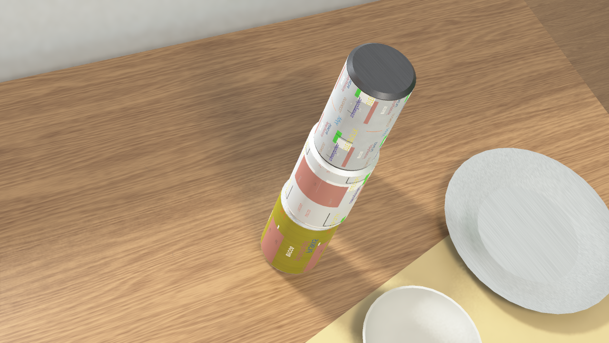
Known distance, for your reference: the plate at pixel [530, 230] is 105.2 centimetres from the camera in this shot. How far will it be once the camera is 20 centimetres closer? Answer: It works out to 85.2 centimetres.
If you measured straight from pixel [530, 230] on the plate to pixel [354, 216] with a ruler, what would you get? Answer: 19.9 centimetres
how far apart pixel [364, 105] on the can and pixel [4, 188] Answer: I get 38.6 centimetres.
